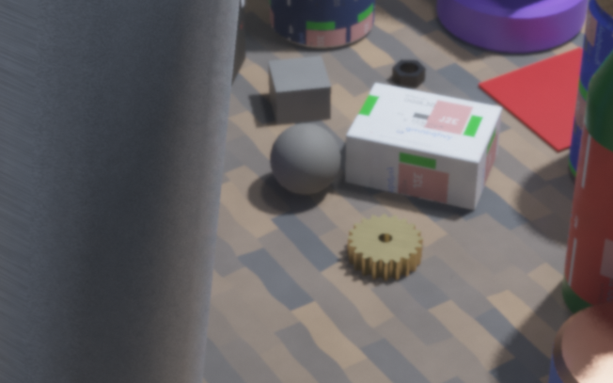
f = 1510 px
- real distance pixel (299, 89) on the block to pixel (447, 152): 12 centimeters.
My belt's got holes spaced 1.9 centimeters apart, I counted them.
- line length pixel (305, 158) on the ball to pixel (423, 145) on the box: 7.1 centimeters.
